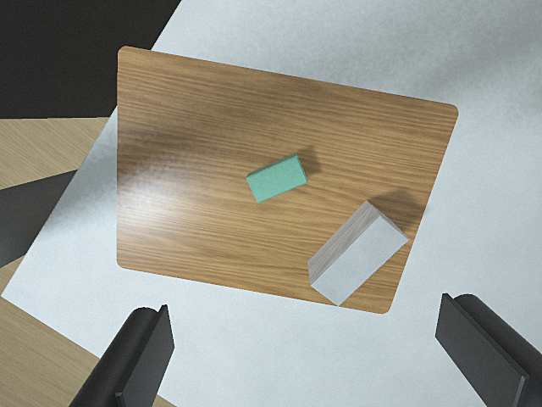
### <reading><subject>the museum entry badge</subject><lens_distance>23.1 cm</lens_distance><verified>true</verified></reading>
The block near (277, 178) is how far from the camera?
Maybe 27.4 cm.

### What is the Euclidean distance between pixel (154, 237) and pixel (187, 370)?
About 19.5 cm apart.

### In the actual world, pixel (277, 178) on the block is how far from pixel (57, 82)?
About 72.9 cm, straight-line.

